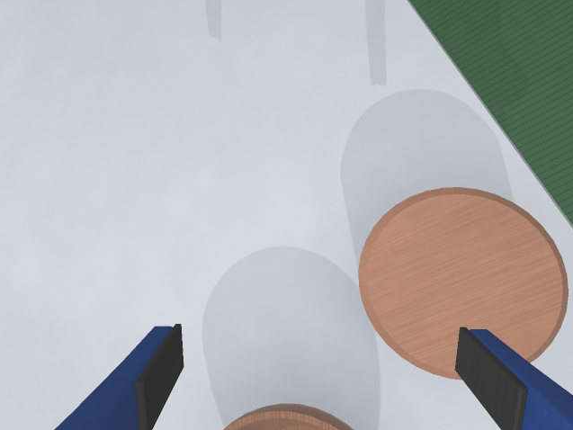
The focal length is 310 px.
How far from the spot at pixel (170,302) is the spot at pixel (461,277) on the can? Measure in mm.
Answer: 172 mm
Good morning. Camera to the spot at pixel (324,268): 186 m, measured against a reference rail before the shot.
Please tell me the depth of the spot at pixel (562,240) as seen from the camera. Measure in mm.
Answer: 158 mm
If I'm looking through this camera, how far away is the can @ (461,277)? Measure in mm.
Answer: 136 mm
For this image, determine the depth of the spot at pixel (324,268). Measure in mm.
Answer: I think there's been a mix-up: it looks like 186 mm, not 186 m.
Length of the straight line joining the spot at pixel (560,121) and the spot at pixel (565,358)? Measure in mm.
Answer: 1113 mm
